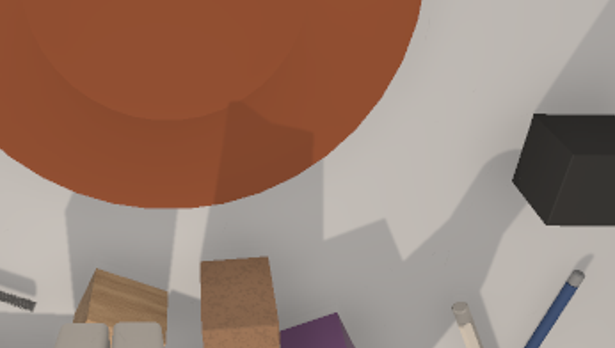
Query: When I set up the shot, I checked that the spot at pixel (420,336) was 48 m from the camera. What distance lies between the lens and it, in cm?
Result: Roughly 48.1 cm. The 48 m figure must have the wrong number or unit.
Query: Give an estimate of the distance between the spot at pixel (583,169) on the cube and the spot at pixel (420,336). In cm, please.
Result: About 17.7 cm.
